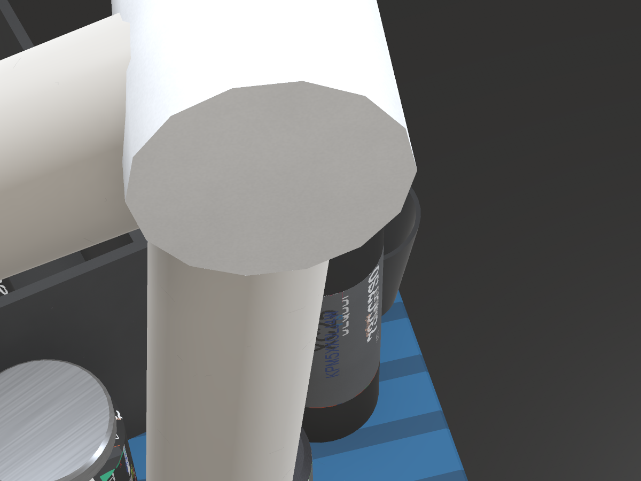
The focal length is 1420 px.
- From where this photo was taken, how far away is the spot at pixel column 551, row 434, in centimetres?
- Estimated at 194.7 cm.
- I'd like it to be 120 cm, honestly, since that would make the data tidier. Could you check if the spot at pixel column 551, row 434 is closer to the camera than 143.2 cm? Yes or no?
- no
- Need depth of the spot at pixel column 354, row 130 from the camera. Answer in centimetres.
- Looks like 32 cm.
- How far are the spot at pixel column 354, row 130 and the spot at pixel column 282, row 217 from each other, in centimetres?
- About 3.3 cm apart.
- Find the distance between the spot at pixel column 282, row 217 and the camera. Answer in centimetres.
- Maybe 34.1 cm.
